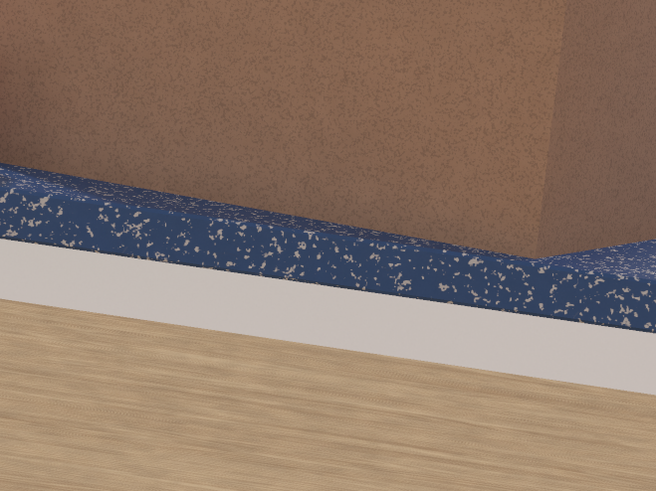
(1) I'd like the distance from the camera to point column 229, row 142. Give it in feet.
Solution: approx. 9.2 feet
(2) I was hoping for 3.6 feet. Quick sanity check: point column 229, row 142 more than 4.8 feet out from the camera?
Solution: yep
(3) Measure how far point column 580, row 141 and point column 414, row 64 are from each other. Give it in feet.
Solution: approx. 0.3 feet
